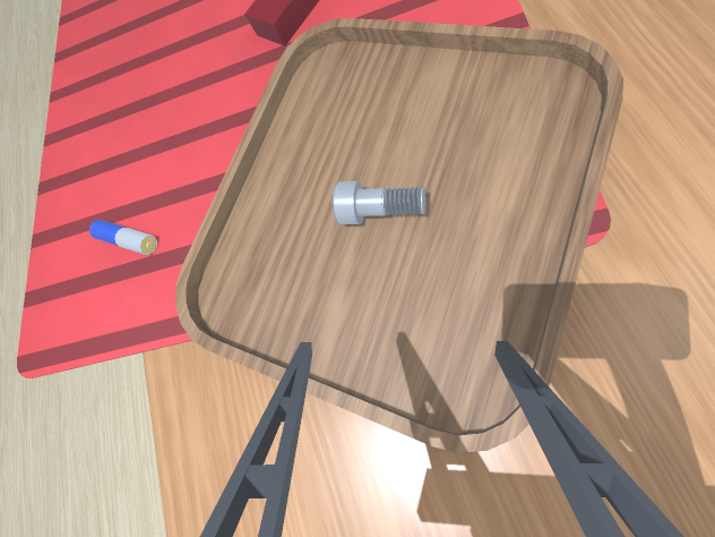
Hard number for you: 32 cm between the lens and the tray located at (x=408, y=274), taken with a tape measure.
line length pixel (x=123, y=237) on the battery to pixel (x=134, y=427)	178.6 cm
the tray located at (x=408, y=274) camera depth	32 cm
